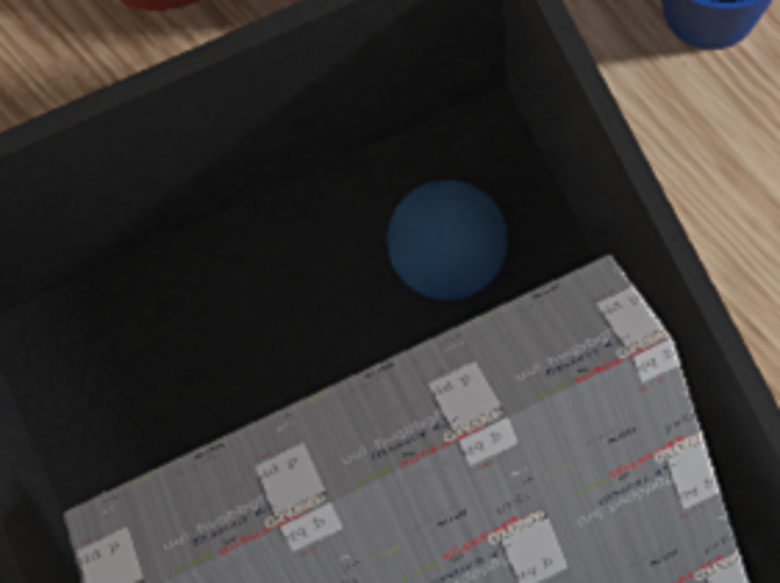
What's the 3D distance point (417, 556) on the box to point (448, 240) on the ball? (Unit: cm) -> around 23.8 cm
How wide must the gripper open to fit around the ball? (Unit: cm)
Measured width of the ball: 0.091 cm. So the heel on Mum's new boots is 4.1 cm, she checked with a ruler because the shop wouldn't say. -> About 5.4 cm, going by the photo. Is 0.091 cm a typo?
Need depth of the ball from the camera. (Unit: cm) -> around 91.2 cm
